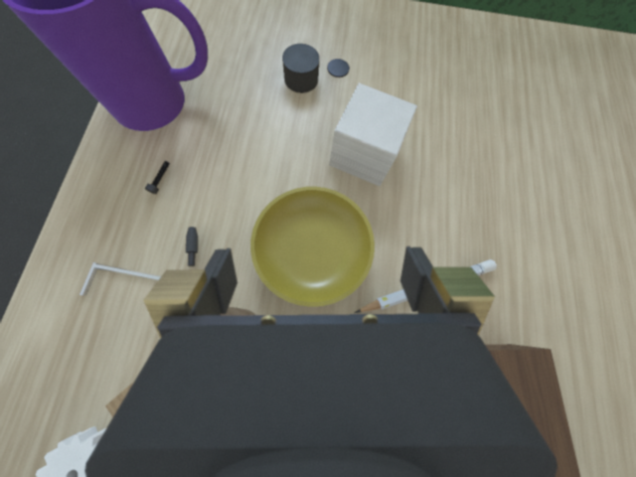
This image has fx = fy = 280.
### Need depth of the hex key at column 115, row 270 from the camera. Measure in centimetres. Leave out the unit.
20.9

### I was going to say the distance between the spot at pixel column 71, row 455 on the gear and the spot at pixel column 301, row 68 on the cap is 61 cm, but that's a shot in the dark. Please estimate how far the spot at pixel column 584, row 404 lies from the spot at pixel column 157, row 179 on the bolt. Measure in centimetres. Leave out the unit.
36.7

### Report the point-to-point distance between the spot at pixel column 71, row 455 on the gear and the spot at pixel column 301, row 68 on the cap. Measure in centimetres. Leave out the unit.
32

